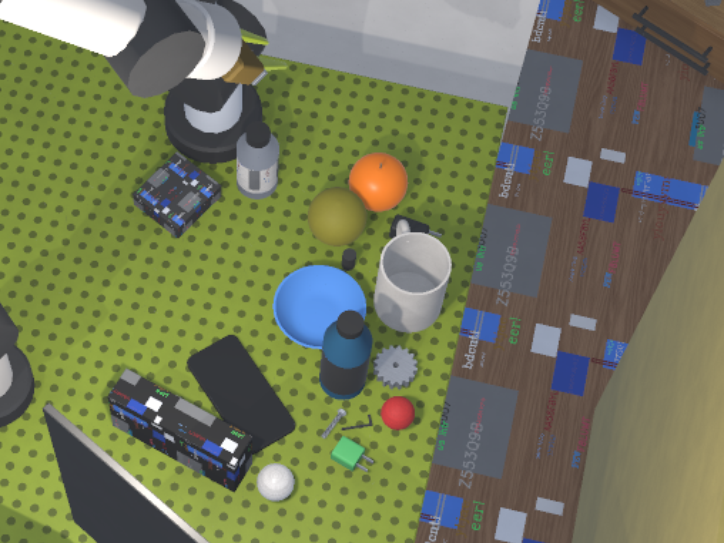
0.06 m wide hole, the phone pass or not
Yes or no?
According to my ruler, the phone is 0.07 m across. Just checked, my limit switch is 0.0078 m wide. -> No
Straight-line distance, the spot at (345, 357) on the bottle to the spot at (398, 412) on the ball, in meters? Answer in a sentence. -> The Euclidean distance from the spot at (345, 357) on the bottle to the spot at (398, 412) on the ball measures 0.11 m.
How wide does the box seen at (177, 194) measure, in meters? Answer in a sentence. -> Edge to edge, the box seen at (177, 194) spans 0.09 m.
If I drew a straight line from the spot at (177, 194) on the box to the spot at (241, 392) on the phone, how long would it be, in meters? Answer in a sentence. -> The segment joining the spot at (177, 194) on the box and the spot at (241, 392) on the phone has a length of 0.28 m.
